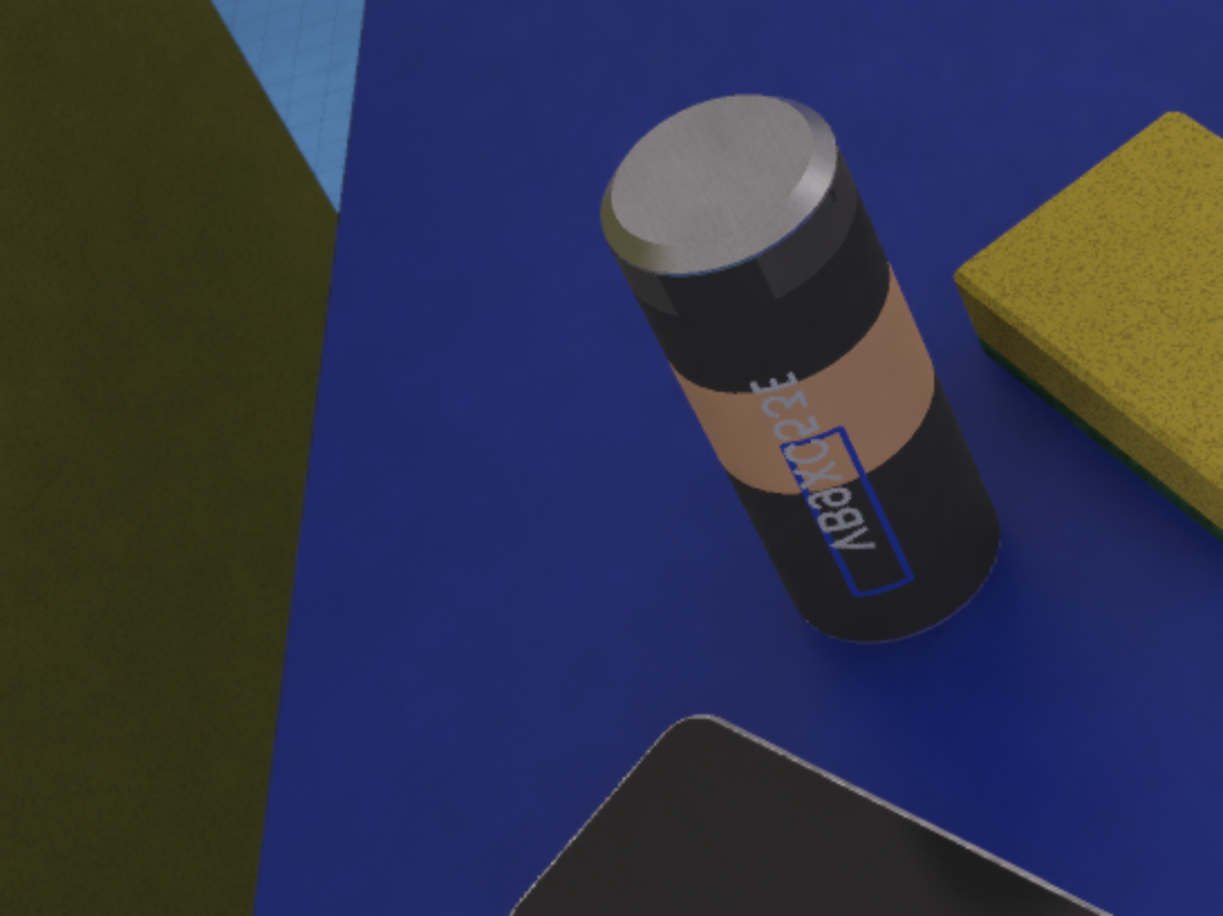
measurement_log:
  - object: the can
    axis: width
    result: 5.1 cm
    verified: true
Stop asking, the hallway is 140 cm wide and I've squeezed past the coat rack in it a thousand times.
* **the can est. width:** 5.1 cm
